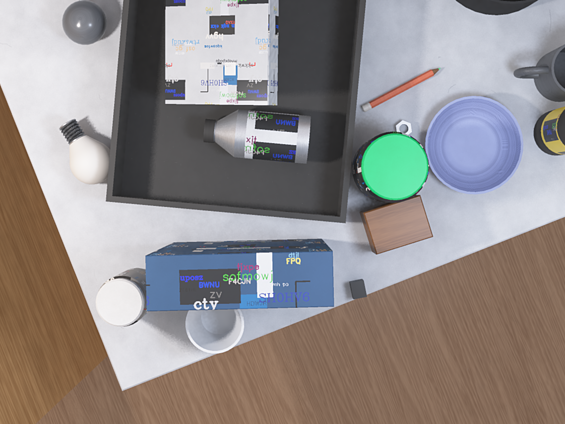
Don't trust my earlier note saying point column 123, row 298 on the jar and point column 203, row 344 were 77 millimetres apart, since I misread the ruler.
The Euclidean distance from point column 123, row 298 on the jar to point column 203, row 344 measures 143 millimetres.
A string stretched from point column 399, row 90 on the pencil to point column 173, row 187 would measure 322 millimetres.
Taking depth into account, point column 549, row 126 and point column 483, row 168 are 114 millimetres apart.
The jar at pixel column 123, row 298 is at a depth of 1203 millimetres.
